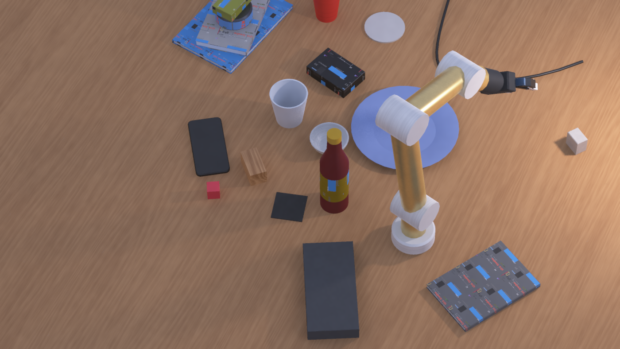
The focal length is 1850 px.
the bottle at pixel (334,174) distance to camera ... 377 centimeters
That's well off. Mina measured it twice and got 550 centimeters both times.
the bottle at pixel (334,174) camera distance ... 550 centimeters
